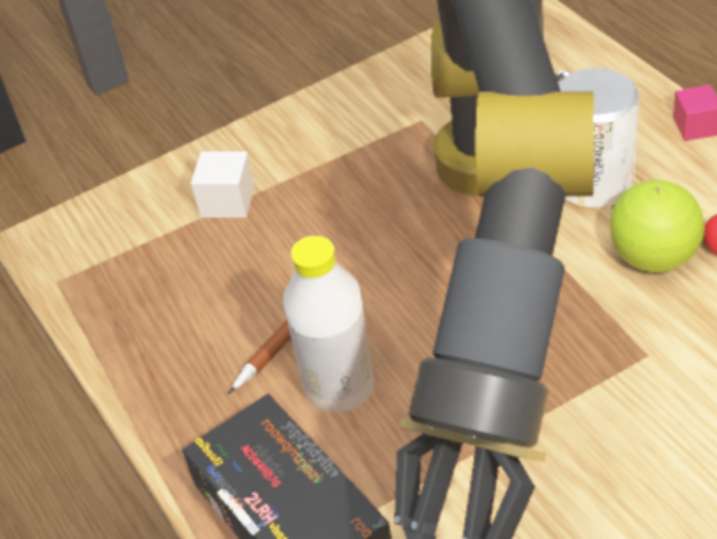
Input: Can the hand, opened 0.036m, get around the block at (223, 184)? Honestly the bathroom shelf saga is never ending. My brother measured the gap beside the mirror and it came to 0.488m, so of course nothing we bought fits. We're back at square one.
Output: No.
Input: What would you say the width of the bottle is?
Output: 0.054m.
